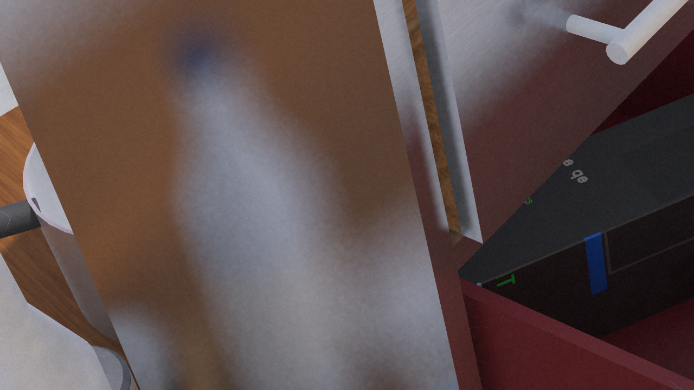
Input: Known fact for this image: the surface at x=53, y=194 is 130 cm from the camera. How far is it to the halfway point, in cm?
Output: 65 cm
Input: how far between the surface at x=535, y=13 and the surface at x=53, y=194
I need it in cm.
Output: 68 cm
